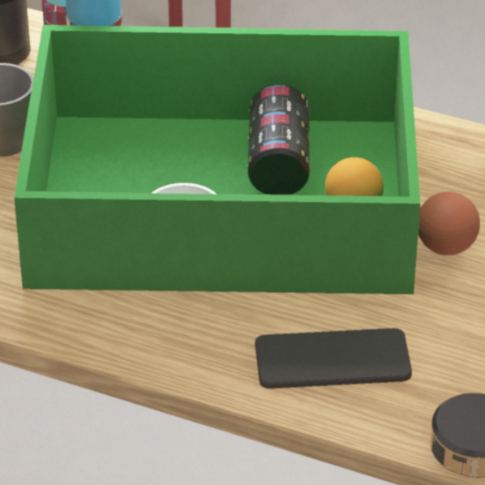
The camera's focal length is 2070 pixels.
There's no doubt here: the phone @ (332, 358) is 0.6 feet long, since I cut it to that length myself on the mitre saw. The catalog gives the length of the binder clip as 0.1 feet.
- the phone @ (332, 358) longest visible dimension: 0.6 feet.
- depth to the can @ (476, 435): 7.8 feet.
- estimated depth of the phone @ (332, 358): 8.2 feet.
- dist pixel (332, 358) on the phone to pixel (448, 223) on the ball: 0.8 feet.
